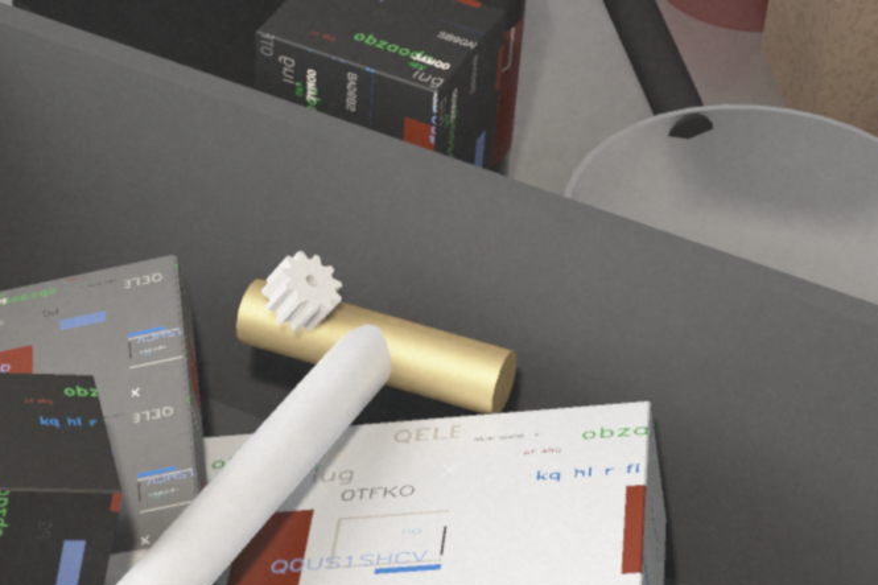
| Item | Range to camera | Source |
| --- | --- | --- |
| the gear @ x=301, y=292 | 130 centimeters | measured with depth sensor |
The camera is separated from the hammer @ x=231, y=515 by 118.7 centimeters.
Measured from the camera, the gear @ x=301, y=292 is 130 centimeters away.
